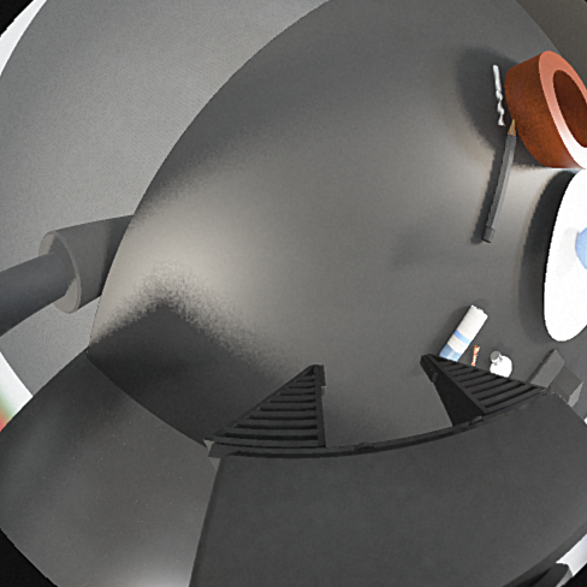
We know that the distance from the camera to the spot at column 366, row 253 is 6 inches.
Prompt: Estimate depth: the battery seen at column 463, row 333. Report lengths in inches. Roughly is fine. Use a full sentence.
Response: The distance from the camera to the battery seen at column 463, row 333 is 6 inches.

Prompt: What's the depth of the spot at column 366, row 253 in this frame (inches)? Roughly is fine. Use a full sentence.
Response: The distance from the camera to the spot at column 366, row 253 is 6 inches.

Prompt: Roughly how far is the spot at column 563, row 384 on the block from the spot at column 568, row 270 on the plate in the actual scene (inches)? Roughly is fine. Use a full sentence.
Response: Taking depth into account, the spot at column 563, row 384 on the block and the spot at column 568, row 270 on the plate are 7 inches apart.

